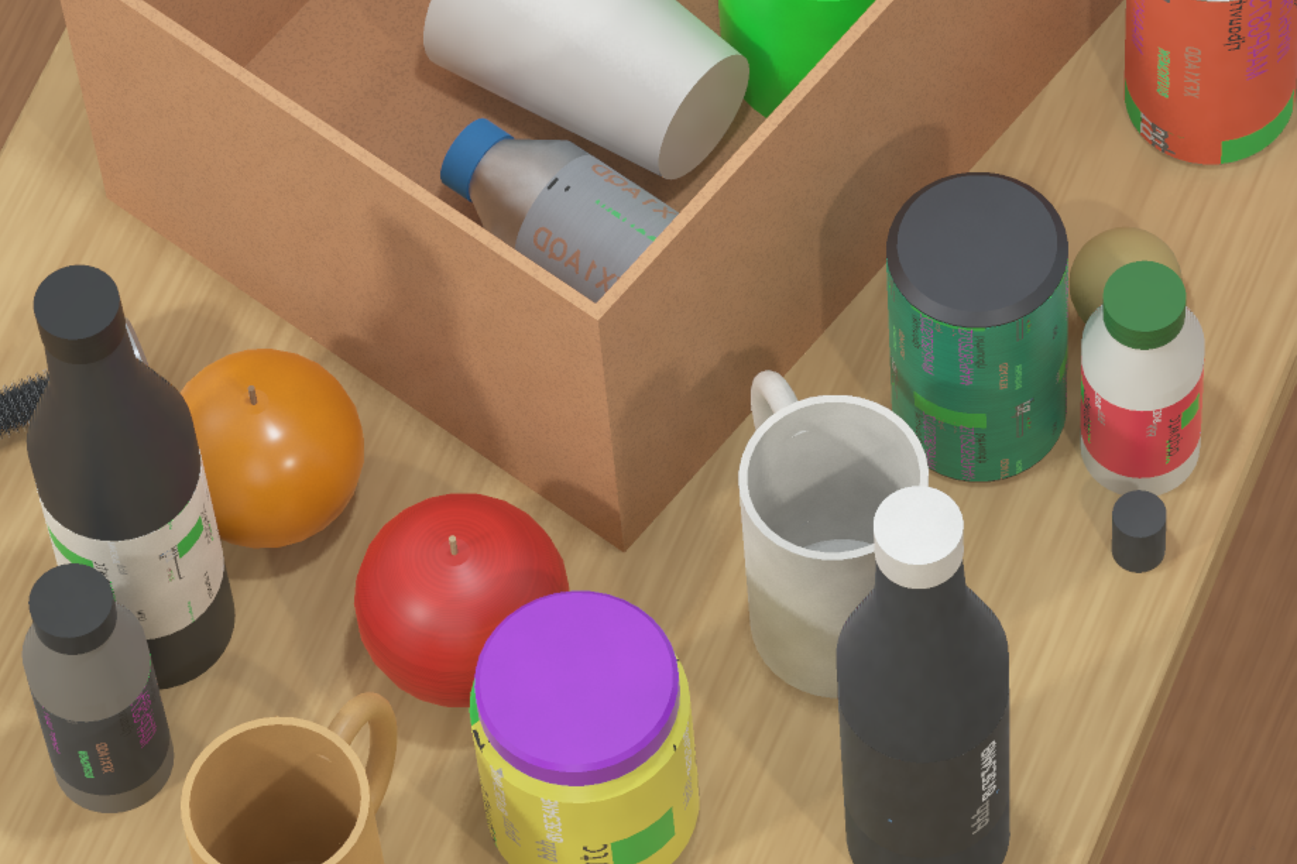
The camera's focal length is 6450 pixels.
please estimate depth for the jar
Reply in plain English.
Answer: The jar sits about 226 cm away.
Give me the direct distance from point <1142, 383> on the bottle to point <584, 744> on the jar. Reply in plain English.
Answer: Somewhere around 25 cm.
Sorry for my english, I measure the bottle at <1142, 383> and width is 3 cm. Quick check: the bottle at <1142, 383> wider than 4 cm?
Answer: no
